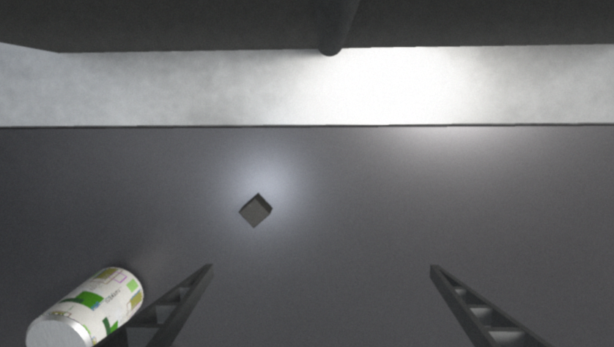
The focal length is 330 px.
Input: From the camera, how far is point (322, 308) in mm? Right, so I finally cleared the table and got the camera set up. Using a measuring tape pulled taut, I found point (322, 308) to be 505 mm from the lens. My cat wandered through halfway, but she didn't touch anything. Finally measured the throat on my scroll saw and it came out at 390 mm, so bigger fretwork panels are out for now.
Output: 505 mm.
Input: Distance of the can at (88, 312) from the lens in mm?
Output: 409 mm.
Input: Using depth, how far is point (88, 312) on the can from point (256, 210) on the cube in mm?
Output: 237 mm.
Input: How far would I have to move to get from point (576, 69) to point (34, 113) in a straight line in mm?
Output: 2114 mm.
